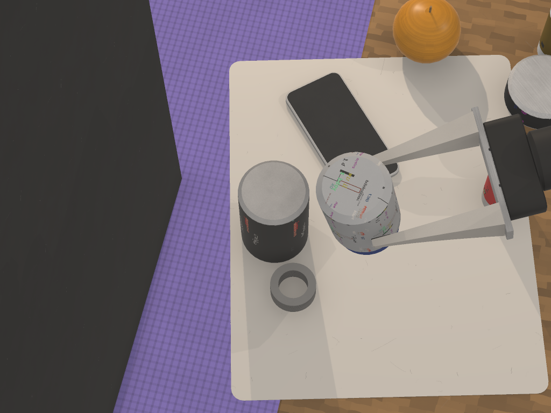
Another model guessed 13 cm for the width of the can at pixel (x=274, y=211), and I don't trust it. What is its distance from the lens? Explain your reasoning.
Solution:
Physical span ~ 7.1 cm
Edges: (239, 211), (308, 211)
Span in the image = 308 - 239 = 69 px
Focal length ~ 1200 px
Depth = focal length * physical span / span in the image = 1200 * 7.1 / 69 = 123.5 cm
